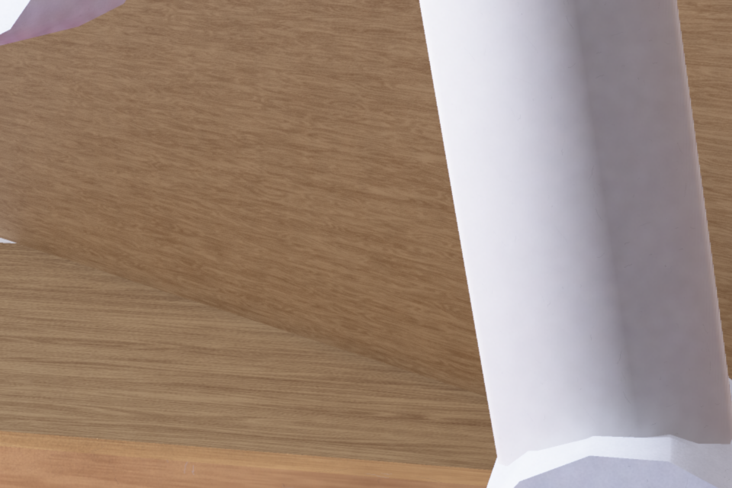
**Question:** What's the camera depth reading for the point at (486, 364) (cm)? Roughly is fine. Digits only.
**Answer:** 50

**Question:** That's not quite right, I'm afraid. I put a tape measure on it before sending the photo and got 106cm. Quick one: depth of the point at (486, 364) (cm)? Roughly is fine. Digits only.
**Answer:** 106

